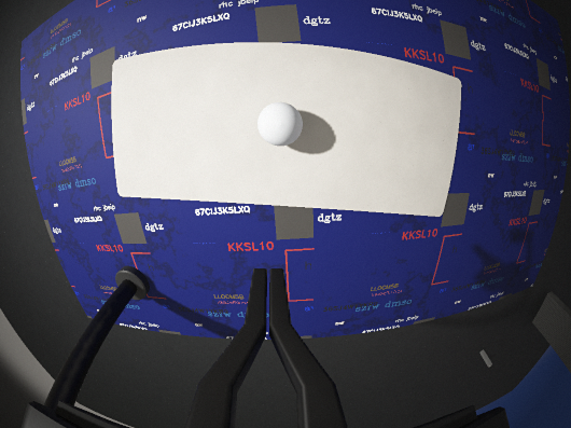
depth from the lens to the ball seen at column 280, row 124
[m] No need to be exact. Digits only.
0.32
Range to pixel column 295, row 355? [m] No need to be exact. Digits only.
0.07
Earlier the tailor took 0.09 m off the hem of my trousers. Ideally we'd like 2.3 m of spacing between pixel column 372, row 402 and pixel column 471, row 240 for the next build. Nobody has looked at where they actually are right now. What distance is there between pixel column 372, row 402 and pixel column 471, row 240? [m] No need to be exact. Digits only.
2.27
